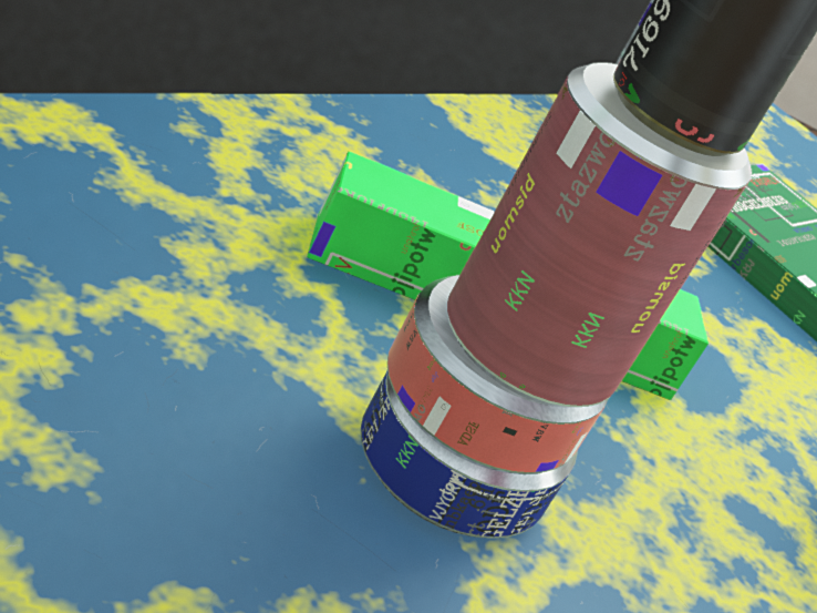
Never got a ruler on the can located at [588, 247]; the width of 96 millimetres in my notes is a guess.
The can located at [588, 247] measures 71 millimetres across.
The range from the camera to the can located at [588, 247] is 430 millimetres.
